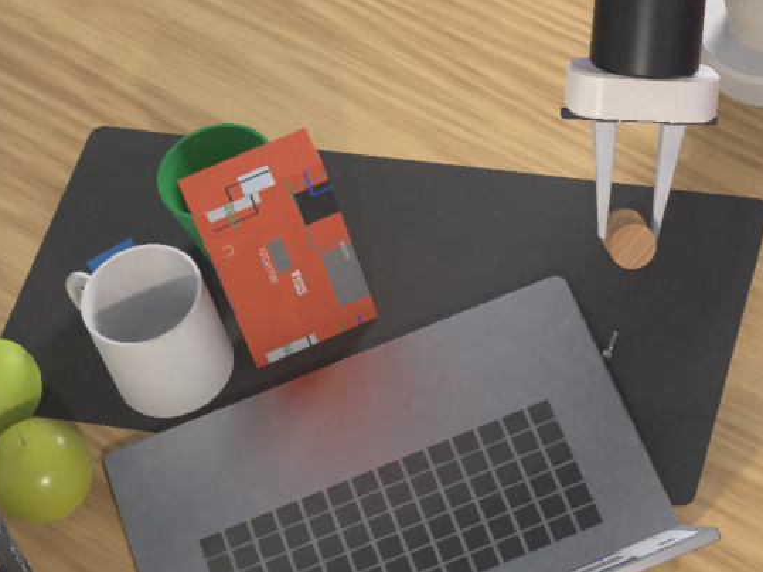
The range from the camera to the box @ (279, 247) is 2 m.
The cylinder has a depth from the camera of 1.9 m.
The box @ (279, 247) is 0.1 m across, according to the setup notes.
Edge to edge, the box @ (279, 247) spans 0.1 m.
